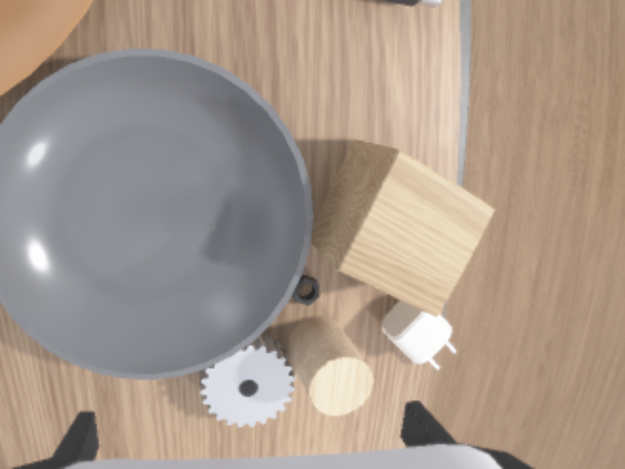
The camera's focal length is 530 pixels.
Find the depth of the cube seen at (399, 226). Roughly 208 mm from the viewpoint.
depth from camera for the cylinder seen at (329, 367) The cylinder seen at (329, 367) sits about 222 mm away.
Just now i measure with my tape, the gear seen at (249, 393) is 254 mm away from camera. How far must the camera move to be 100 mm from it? It works out to 154 mm.
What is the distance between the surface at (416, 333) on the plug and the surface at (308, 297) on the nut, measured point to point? 58 mm
